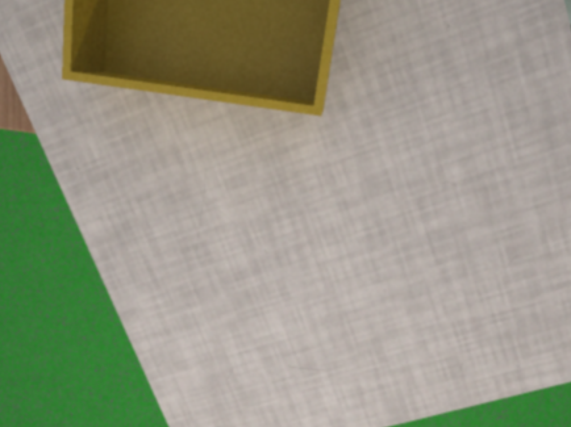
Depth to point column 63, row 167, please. Around 463 mm
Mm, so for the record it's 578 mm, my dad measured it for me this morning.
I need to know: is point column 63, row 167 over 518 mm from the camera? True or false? True
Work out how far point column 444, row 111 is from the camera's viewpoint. Around 533 mm
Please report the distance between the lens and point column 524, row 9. Around 508 mm
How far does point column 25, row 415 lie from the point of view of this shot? Around 2015 mm
